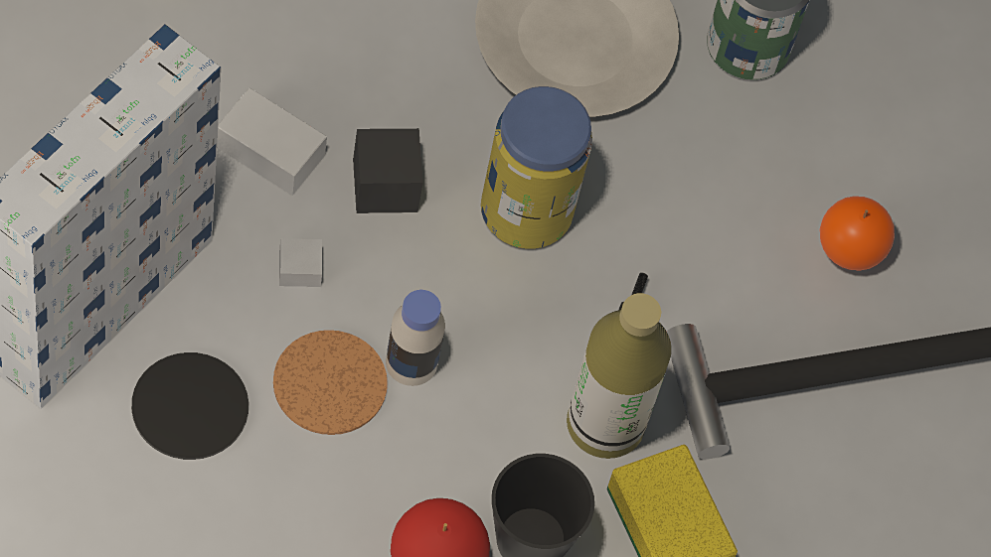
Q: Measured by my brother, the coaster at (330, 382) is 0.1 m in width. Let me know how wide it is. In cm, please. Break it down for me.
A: Real size ≈ 10.0 cm, as given
So the width is 10.0 cm.
